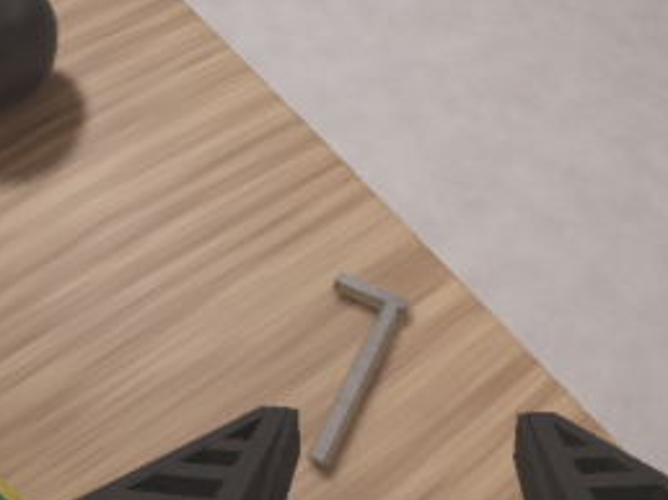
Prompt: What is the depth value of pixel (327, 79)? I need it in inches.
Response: 44.1 inches

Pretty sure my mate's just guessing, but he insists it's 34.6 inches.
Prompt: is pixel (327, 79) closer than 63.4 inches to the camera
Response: yes

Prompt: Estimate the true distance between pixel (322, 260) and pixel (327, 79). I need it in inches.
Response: 39.3 inches

